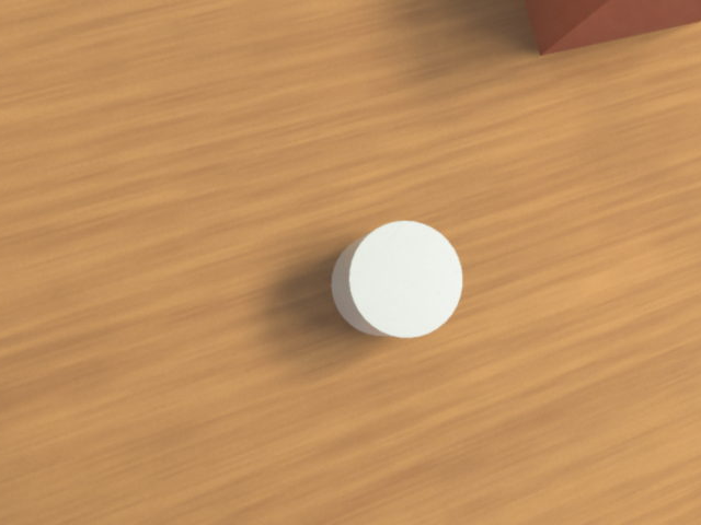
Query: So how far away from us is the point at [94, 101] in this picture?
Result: 175 millimeters.
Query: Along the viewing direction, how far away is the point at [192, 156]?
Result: 178 millimeters.
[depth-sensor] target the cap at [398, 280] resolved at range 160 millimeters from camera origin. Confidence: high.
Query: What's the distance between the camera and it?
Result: 160 millimeters.
